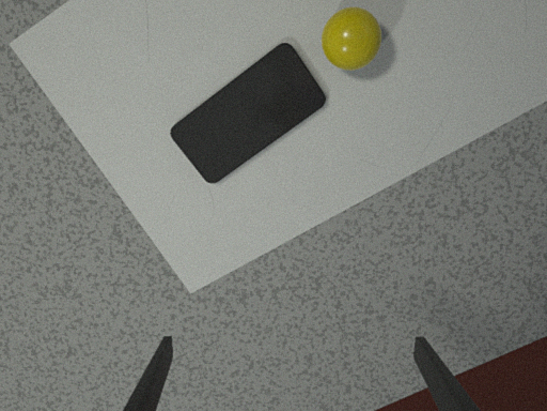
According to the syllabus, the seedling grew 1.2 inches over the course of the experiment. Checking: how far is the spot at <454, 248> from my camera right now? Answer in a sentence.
The spot at <454, 248> has a depth from the camera of 18.7 inches.
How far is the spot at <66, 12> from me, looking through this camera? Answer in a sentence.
The camera is separated from the spot at <66, 12> by 16 inches.
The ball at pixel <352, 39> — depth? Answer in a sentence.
The camera is separated from the ball at pixel <352, 39> by 14.3 inches.
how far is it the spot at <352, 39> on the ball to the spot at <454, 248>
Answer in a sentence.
The Euclidean distance from the spot at <352, 39> on the ball to the spot at <454, 248> measures 9.8 inches.
